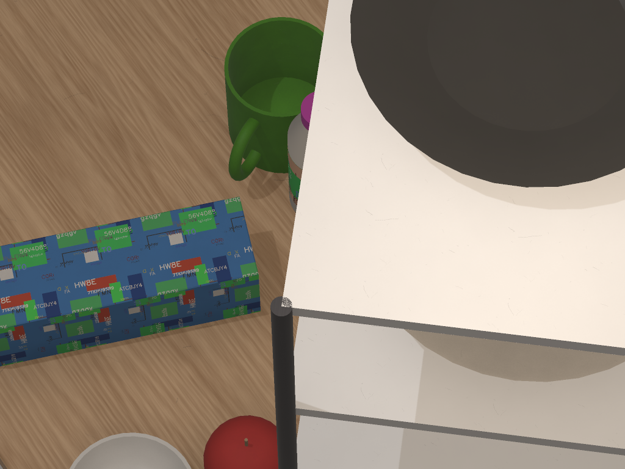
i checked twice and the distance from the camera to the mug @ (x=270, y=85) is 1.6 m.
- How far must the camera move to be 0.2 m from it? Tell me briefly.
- Going by the figure you gave, it's 1.4 m.
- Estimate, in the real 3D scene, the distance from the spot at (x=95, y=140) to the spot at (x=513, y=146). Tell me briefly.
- It comes to 0.55 m.
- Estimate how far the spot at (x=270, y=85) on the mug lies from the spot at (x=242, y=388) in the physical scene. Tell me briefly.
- Straight line: 0.2 m.
